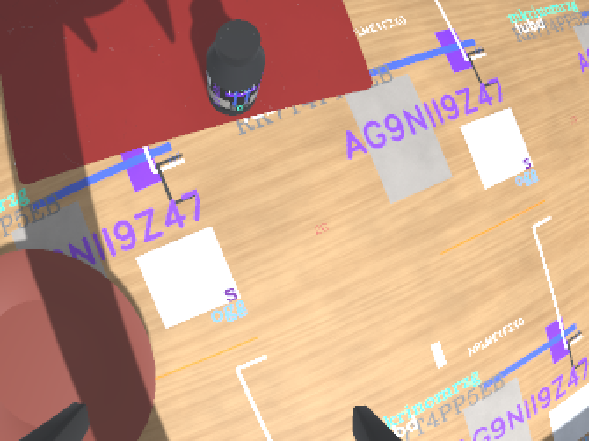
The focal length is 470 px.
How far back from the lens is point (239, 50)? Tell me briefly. I'd estimate 29.3 centimeters.
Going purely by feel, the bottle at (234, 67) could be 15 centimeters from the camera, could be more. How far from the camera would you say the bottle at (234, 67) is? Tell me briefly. 30.8 centimeters from the camera.
